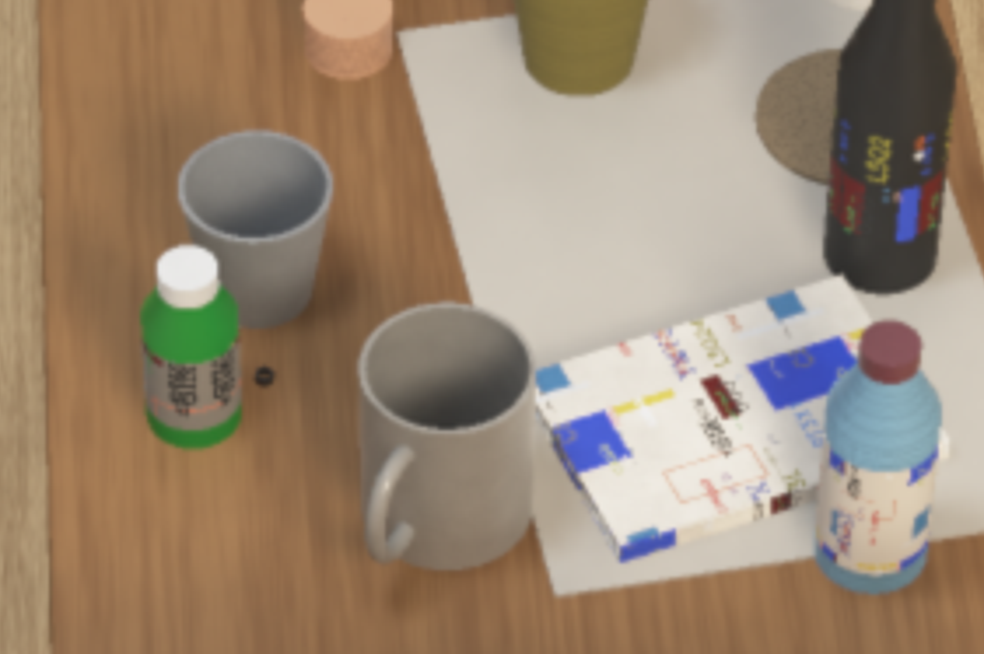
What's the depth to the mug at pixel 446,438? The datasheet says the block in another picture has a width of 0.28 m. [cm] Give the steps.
True span ≈ 8.4 cm
Endpoints: (362, 437), (534, 437)
Span in pixels = 534 − 362 = 172 px
Focal length ≈ 5180 px
Depth = focal length × true span / span in pixels = 5180 × 8.4 / 172 = 253.0 cm
